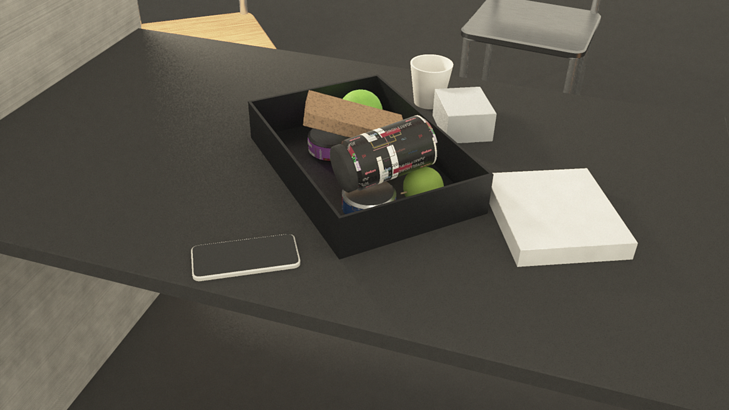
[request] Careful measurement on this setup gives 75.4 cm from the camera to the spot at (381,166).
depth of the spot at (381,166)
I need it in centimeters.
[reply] 75.4 cm
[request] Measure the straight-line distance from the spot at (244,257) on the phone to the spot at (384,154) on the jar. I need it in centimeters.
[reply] approx. 18.3 cm
